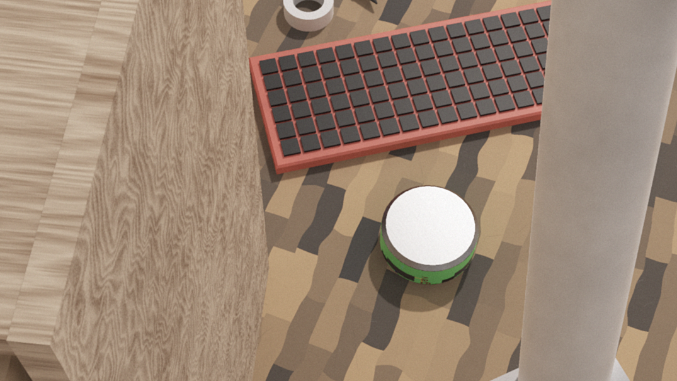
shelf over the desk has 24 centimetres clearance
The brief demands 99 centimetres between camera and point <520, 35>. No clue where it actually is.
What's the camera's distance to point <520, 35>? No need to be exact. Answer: 107 centimetres.
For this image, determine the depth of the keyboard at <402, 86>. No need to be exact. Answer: 104 centimetres.
